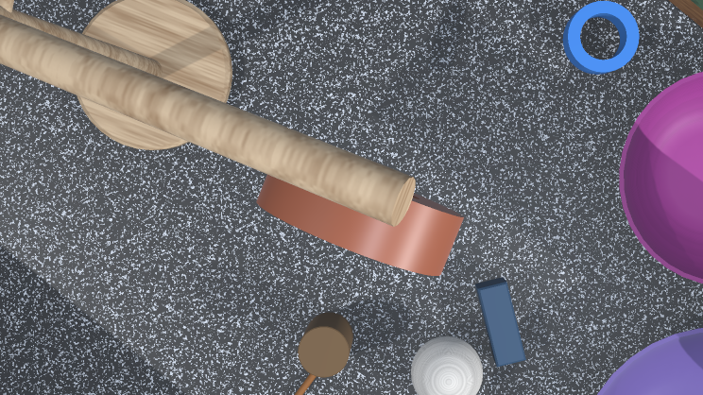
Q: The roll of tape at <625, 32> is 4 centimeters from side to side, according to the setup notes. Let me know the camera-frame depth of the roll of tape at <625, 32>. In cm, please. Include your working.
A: Physical span ~ 4.0 cm (given)
Opposite edges: (567, 54), (634, 20)
Apparent span = sqrt((634 - 567)**2 + (54 - 20)**2) = 75 px
Focal length ~ 890 px
Distance from the camera = focal length * physical span / apparent span = 890 * 4.0 / 75 = 47.5 cm
